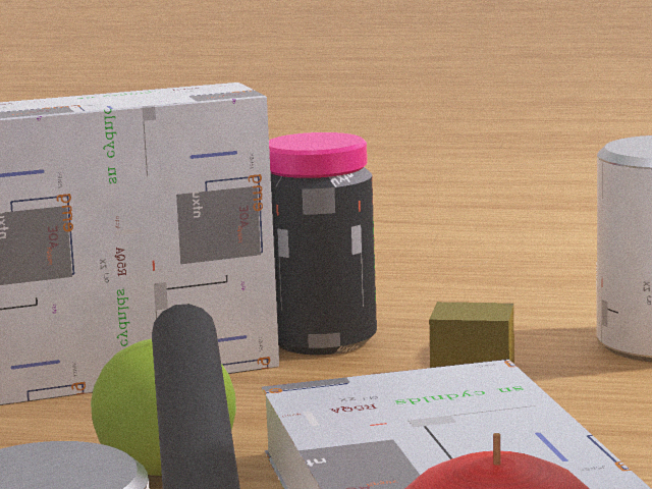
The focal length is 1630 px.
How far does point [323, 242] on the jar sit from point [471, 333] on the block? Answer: Roughly 10.1 centimeters
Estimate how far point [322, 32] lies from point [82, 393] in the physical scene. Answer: Roughly 156.3 centimeters
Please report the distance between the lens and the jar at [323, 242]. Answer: Roughly 87.2 centimeters
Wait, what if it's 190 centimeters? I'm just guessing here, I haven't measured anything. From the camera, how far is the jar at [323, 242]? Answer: Roughly 87.2 centimeters
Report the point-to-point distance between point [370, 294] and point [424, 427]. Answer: Roughly 21.5 centimeters
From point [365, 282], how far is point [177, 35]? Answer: Roughly 154.8 centimeters
